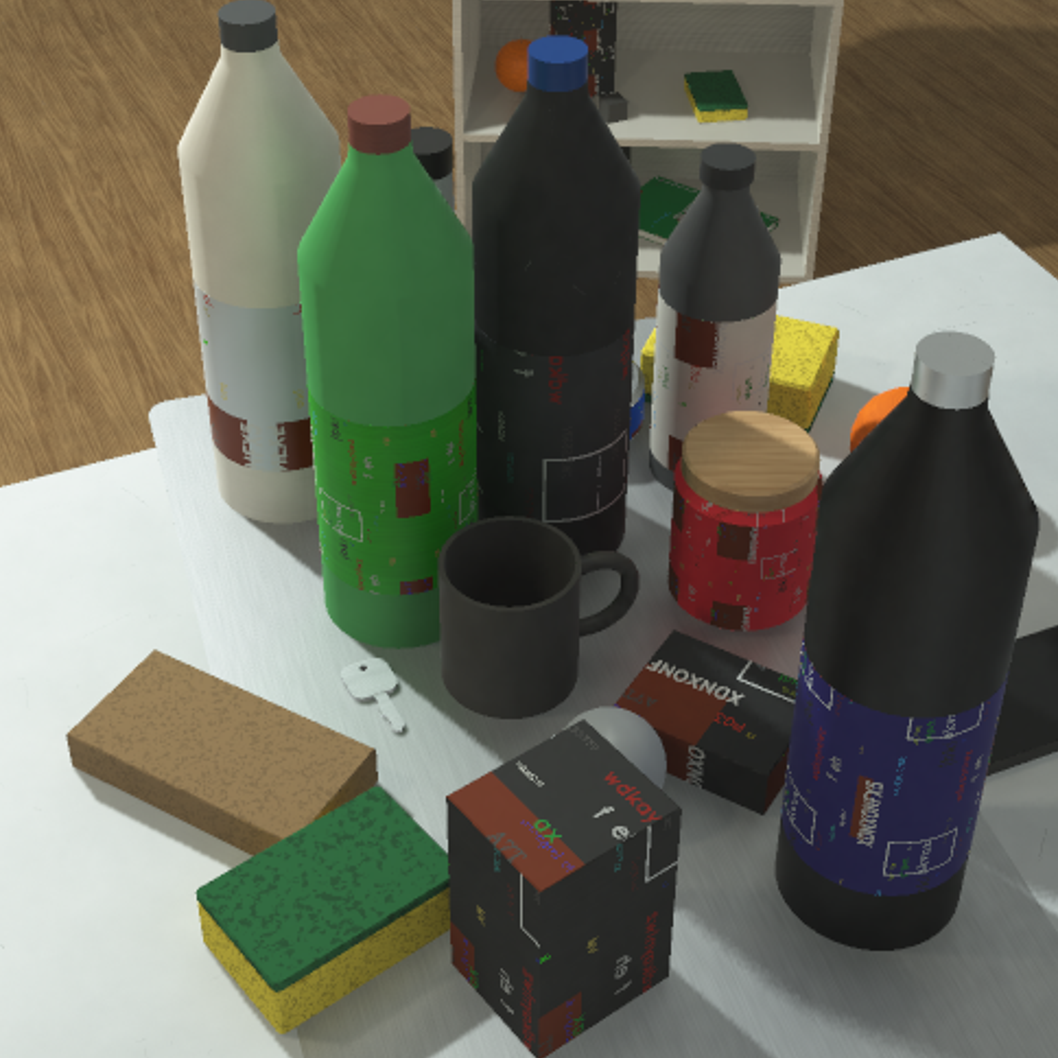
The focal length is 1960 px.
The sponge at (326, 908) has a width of 0.076 metres.
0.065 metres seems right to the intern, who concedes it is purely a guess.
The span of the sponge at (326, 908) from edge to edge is 0.076 metres.
